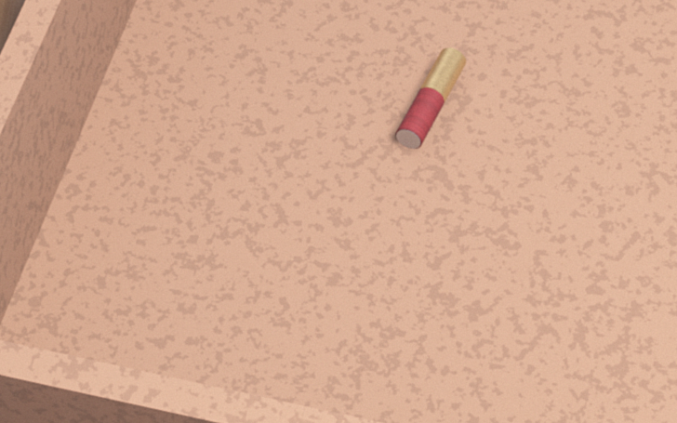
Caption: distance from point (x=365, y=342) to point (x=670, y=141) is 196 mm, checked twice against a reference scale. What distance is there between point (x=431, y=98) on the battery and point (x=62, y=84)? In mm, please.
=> 184 mm
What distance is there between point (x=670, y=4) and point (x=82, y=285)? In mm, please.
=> 350 mm
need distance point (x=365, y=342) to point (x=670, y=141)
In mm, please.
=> 196 mm
